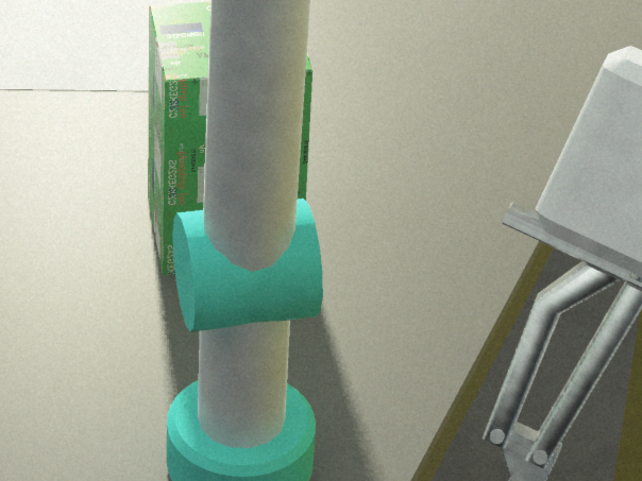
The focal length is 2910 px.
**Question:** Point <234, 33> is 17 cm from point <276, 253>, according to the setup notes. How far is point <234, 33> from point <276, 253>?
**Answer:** It comes to 17 cm.

